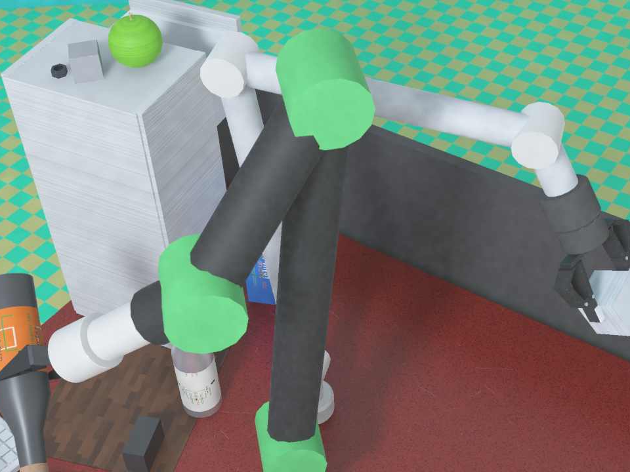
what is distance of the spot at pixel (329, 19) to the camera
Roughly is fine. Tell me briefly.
153 inches from the camera.
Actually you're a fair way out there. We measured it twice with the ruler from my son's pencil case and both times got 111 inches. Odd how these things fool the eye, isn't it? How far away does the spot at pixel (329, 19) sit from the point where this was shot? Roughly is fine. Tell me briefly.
The depth is 111 inches.
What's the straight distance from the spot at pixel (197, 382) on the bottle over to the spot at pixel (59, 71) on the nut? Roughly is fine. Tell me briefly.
Straight line: 14 inches.
